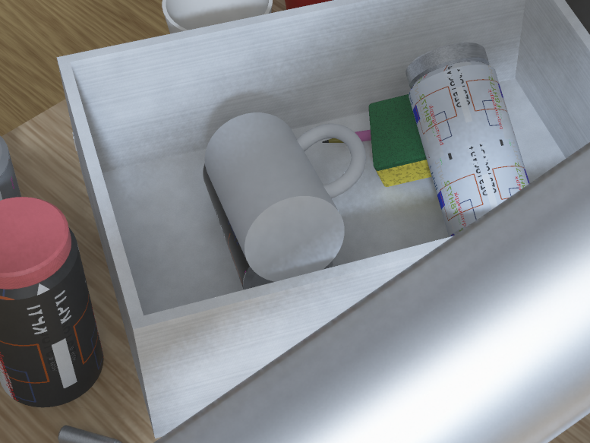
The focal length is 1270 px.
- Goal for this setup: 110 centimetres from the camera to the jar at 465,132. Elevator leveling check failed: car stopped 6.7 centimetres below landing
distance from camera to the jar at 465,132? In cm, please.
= 89
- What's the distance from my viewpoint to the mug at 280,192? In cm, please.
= 78.8
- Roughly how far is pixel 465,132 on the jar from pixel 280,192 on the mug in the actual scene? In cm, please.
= 17
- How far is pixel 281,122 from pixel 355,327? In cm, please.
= 52
